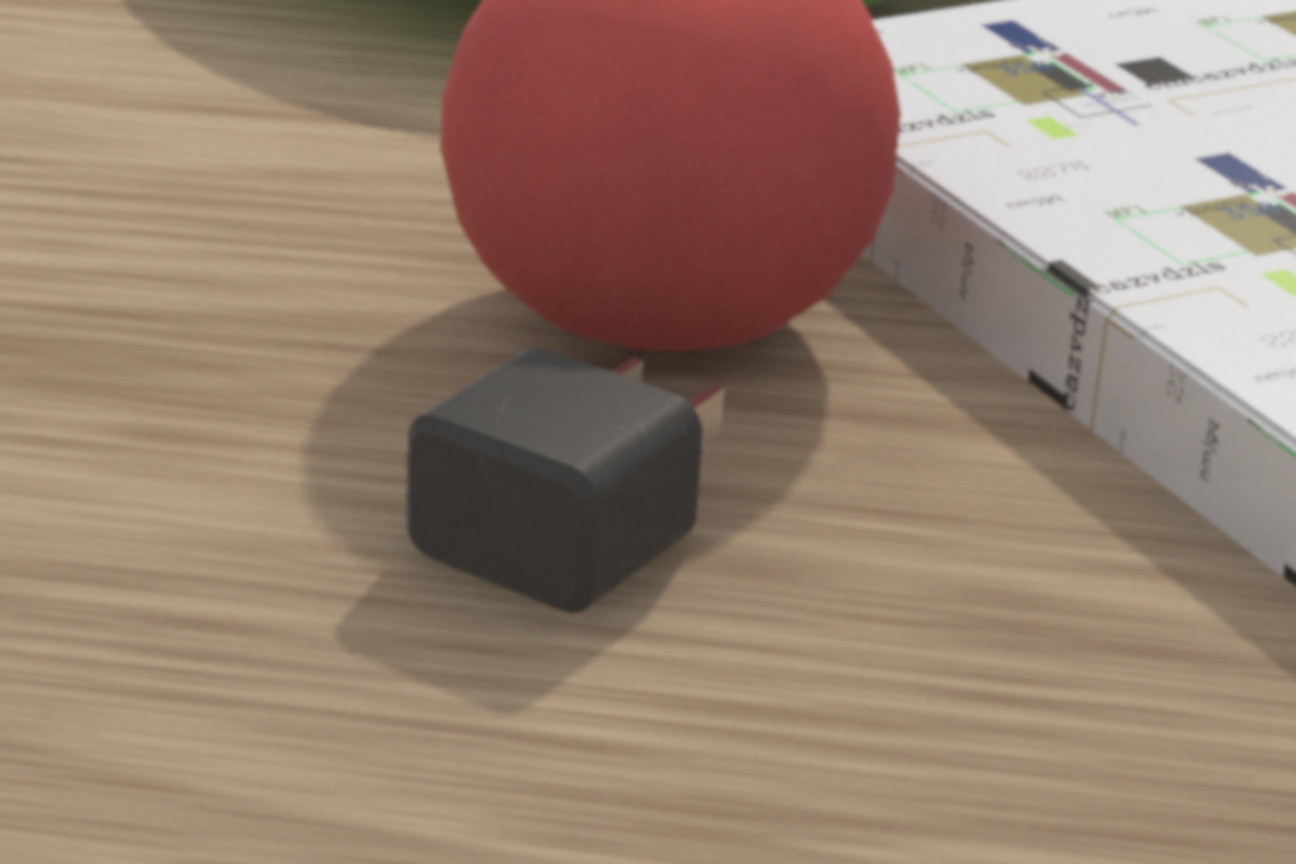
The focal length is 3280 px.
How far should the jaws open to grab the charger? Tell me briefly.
Probably around 3.8 cm.
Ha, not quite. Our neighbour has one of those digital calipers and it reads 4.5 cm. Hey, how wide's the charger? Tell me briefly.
4.5 cm, as you mentioned.
